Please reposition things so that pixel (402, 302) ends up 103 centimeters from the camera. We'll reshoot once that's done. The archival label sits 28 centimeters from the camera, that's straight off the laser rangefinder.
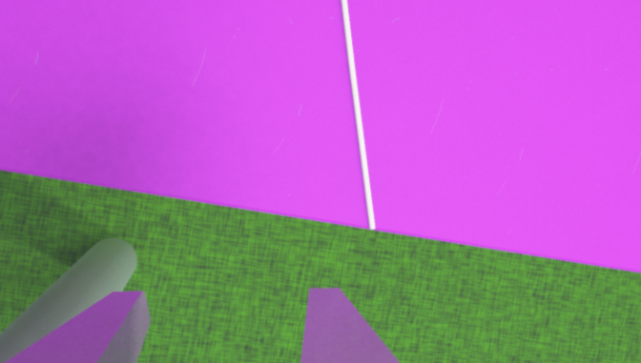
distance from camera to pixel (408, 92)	40 centimeters
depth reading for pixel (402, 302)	126 centimeters
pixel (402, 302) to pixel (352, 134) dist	93 centimeters
